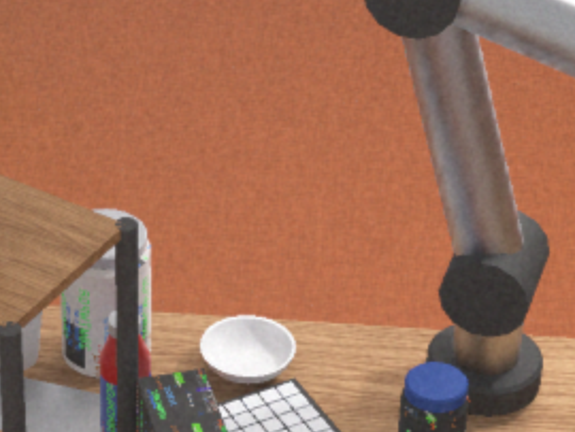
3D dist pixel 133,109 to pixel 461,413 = 2.1 meters
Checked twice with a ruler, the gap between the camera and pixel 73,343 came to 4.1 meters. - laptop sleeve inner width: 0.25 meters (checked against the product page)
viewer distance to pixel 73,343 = 4.1 meters
